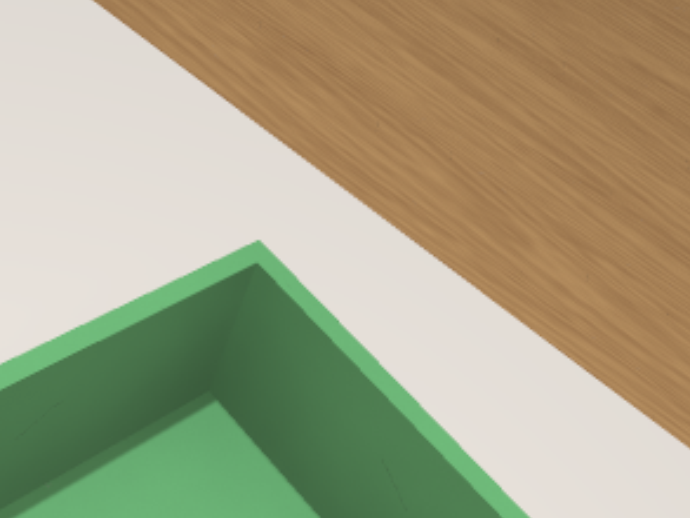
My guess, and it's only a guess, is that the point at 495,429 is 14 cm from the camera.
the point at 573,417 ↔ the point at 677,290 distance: 134.6 cm
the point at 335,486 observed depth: 24.5 cm
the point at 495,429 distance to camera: 29.3 cm
